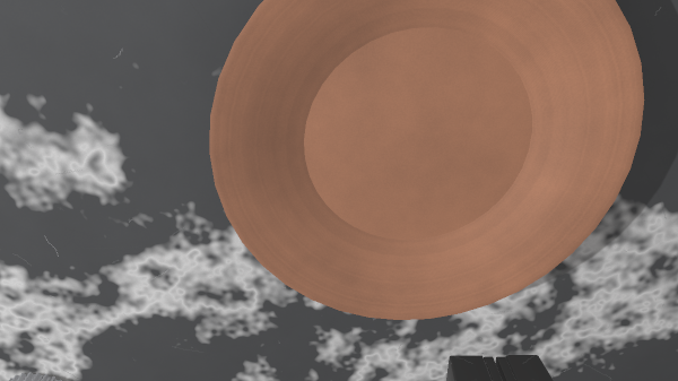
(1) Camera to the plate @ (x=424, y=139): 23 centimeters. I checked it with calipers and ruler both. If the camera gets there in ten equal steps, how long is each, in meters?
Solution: That would be 0.023 m.
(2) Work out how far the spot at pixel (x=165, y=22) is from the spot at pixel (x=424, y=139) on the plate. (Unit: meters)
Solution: I get 0.128 m.
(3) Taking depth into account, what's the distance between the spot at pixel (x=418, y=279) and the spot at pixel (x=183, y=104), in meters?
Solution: I get 0.151 m.
